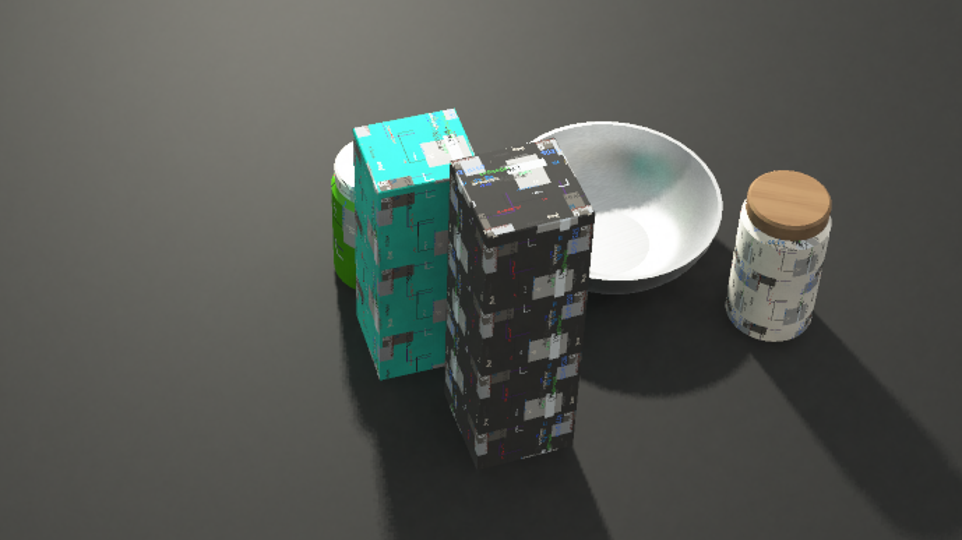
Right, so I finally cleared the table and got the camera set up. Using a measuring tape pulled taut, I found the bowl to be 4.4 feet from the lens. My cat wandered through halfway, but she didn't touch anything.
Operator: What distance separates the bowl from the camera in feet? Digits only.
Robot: 4.4
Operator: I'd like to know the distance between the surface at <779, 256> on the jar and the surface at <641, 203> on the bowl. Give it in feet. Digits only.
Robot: 0.5
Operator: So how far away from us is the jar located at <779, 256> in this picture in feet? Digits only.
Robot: 3.9
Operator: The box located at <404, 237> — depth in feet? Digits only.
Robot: 3.8
